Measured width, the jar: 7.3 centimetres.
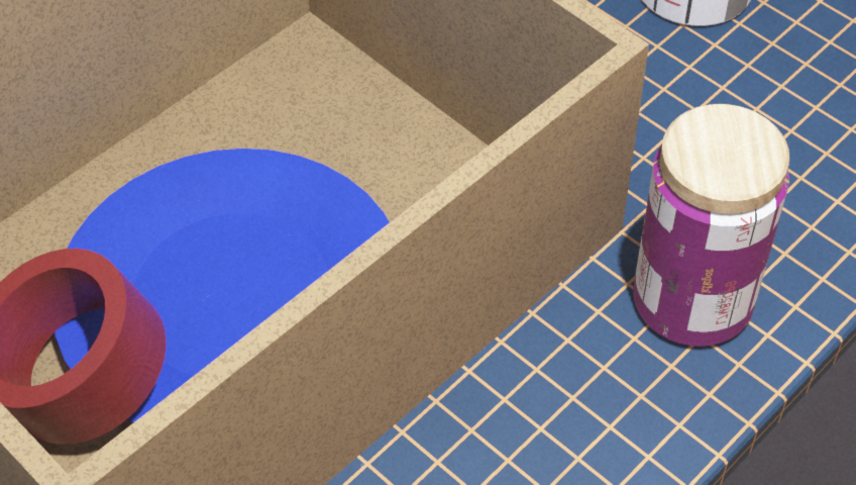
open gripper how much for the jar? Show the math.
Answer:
Actual size = 7.3 cm (given)
There's nothing to calculate: the width is 7.3 cm.
